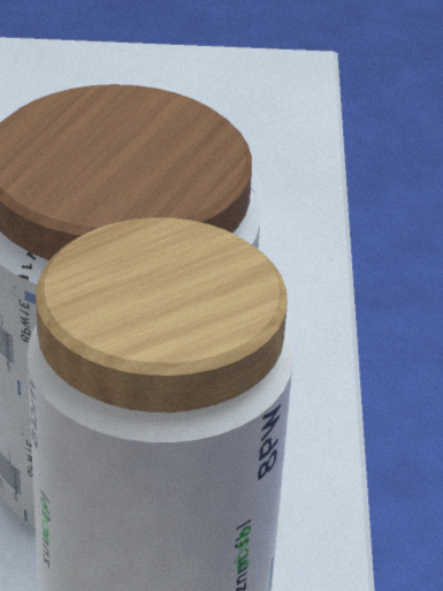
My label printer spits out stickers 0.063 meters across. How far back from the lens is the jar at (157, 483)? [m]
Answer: Approximately 0.389 meters
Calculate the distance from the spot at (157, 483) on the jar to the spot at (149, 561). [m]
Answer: Approximately 0.027 meters
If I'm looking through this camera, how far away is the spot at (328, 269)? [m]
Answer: Approximately 0.649 meters
